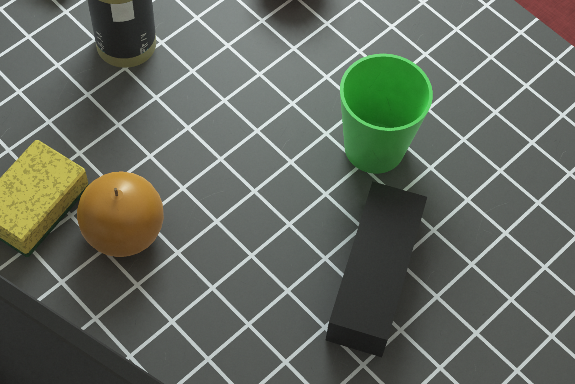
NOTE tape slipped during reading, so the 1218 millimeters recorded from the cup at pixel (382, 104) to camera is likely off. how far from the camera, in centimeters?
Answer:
100.6 centimetres
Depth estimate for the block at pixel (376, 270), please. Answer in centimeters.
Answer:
91.2 centimetres
